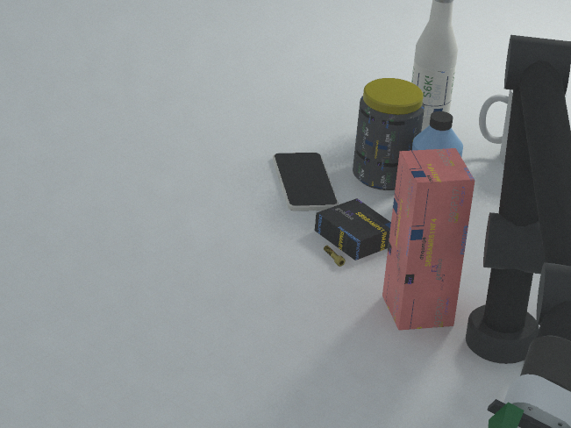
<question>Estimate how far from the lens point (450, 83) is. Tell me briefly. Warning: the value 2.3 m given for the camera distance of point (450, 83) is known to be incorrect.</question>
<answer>Its depth is about 2.72 m.</answer>
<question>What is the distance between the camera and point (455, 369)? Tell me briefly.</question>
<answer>Approximately 2.29 m.</answer>
